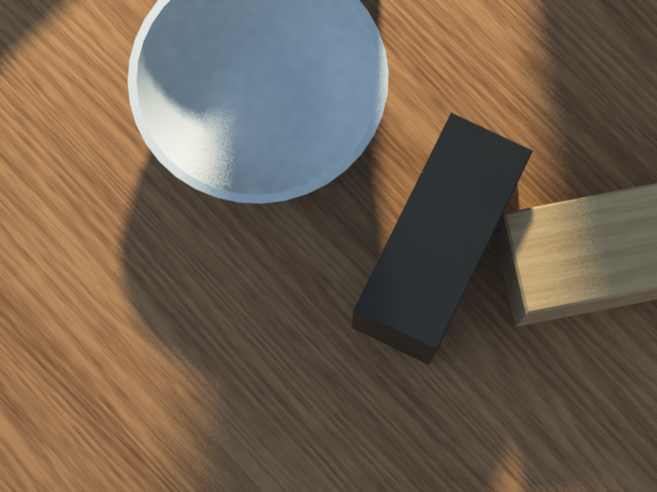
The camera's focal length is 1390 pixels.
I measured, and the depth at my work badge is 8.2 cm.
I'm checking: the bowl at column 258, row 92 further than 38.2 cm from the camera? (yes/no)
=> yes
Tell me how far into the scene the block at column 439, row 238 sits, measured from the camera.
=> 45.5 cm or so.
